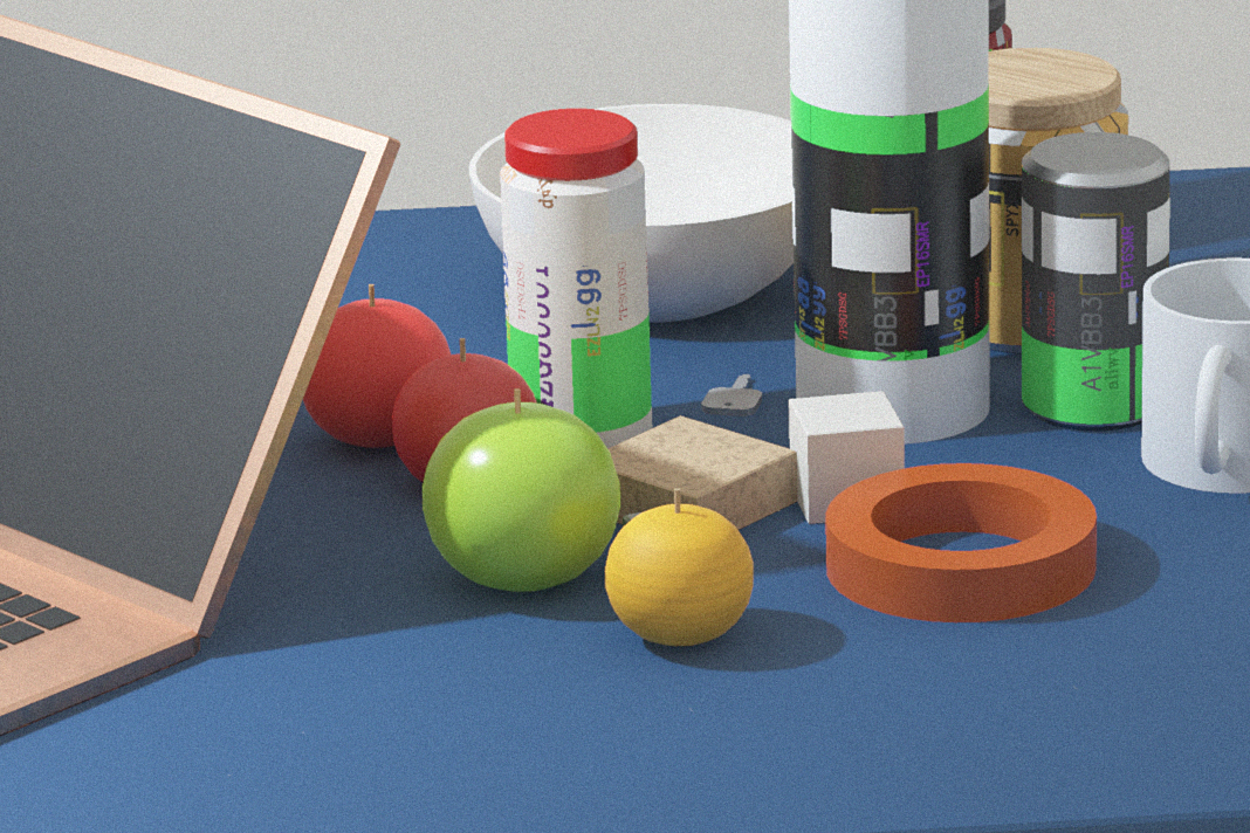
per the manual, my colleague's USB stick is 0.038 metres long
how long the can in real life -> 0.13 metres.
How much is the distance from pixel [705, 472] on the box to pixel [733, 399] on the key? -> My estimate is 0.14 metres.
